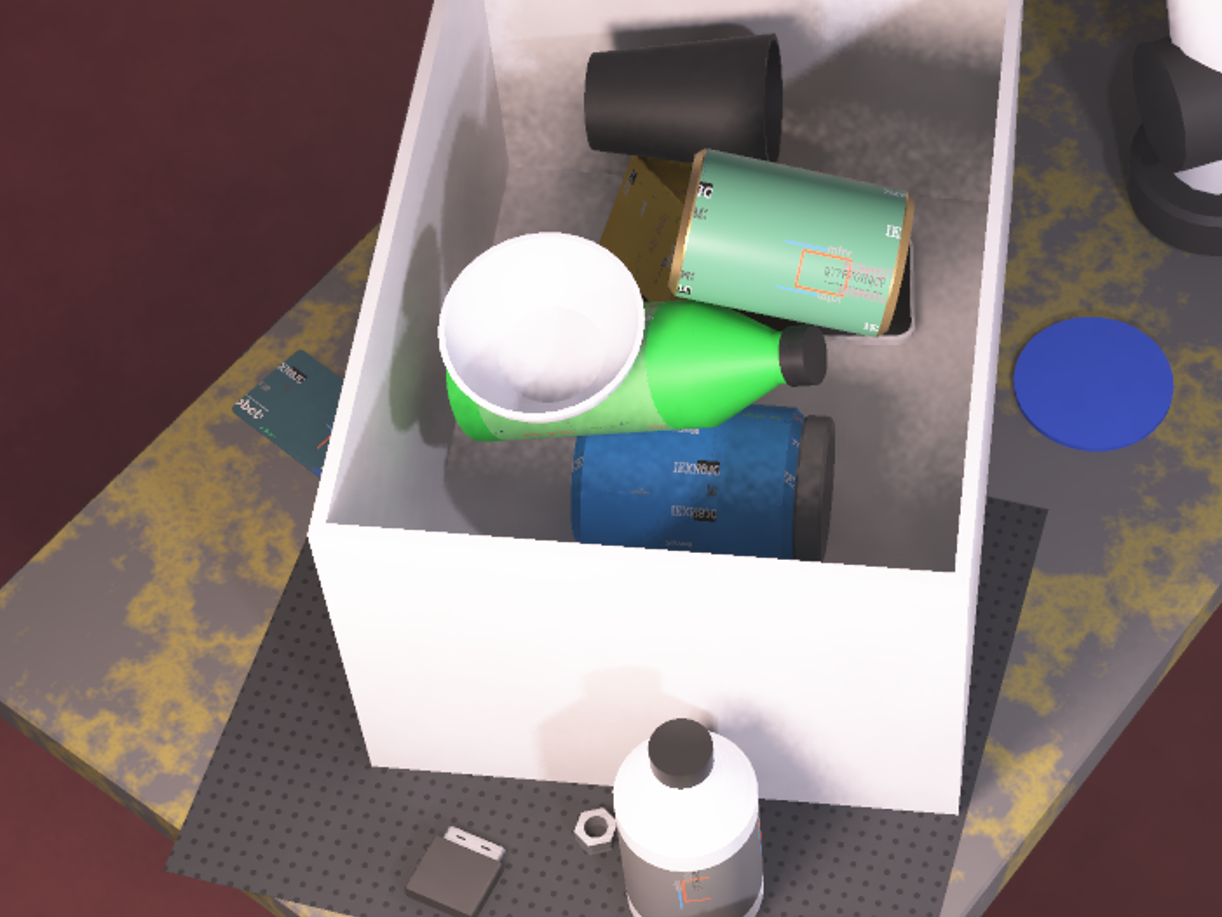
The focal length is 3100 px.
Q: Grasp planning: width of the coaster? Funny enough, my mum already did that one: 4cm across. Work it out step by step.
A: True span ≈ 4.0 cm (as stated)
No estimate is needed, so the answer is 4.0 cm.
